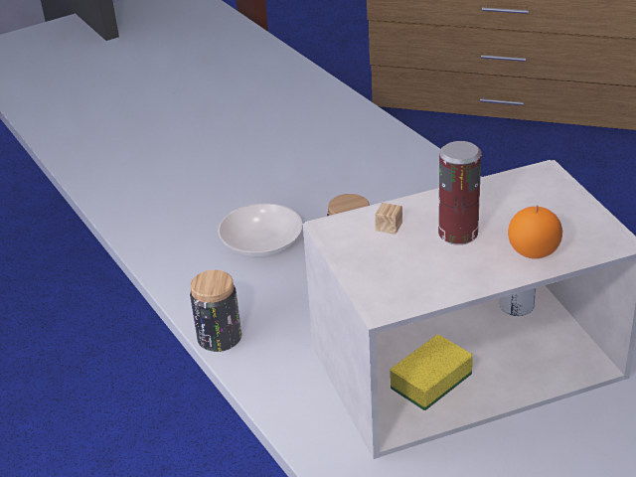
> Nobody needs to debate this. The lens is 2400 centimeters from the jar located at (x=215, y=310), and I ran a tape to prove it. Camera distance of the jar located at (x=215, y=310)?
About 155 centimeters, going by the photo. Is 2400 centimeters a typo?
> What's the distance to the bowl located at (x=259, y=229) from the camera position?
185 centimeters
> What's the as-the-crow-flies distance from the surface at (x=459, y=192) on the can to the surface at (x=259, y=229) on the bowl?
58 centimeters
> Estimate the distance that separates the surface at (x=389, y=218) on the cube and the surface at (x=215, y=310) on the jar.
31 centimeters
